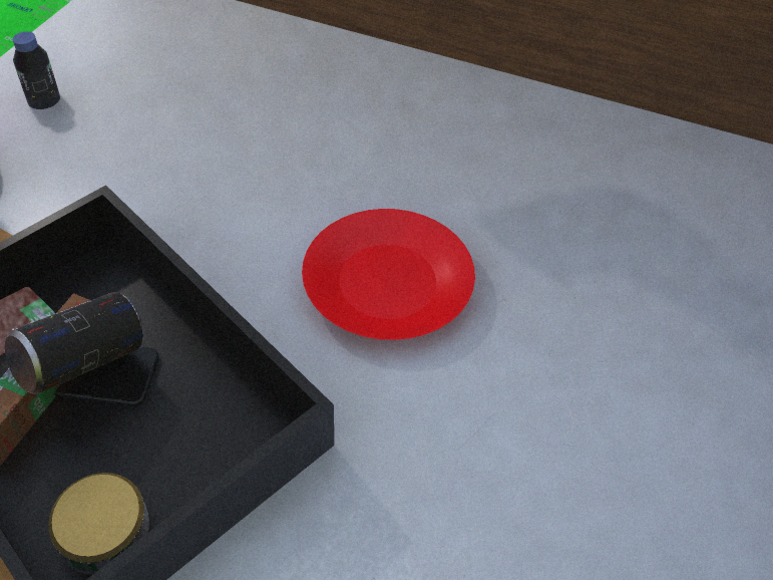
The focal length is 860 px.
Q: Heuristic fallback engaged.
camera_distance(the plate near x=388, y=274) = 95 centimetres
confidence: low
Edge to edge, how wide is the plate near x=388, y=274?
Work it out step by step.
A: Distance ≈ 97.8 cm
Edge pixels: (302, 274), (474, 274)
Size in pixels = 474 - 302 = 172 px
Real size = distance × size in pixels / focal length = 97.8 × 172 / 860 = 19.6 cm
